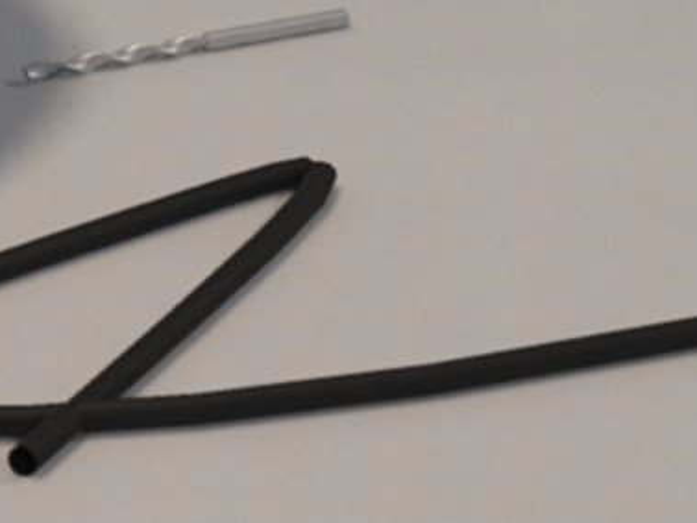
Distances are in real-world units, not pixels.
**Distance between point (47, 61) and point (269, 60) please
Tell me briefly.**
~4.1 centimeters

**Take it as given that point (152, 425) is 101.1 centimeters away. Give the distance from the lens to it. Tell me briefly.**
It's 101.1 centimeters.

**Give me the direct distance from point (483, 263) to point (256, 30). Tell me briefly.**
Straight line: 12.4 centimeters.

